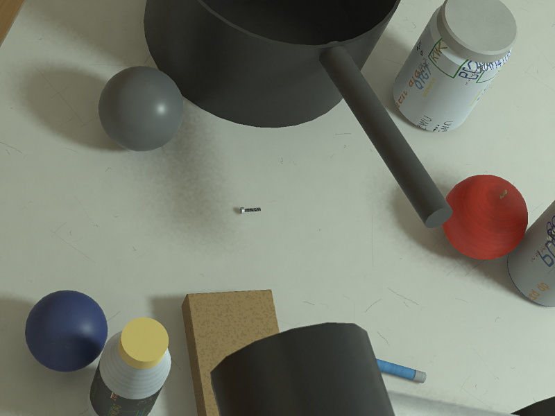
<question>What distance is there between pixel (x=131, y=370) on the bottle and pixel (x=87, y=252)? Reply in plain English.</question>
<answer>The vector from pixel (x=131, y=370) on the bottle to pixel (x=87, y=252) has a length of 6.5 inches.</answer>
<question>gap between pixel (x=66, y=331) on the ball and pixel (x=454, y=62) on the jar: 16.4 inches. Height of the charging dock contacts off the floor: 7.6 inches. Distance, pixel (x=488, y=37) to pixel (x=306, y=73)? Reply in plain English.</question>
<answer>Taking depth into account, pixel (x=488, y=37) and pixel (x=306, y=73) are 6.5 inches apart.</answer>
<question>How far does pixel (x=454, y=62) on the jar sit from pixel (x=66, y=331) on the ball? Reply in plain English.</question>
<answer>Taking depth into account, pixel (x=66, y=331) on the ball and pixel (x=454, y=62) on the jar are 16.4 inches apart.</answer>
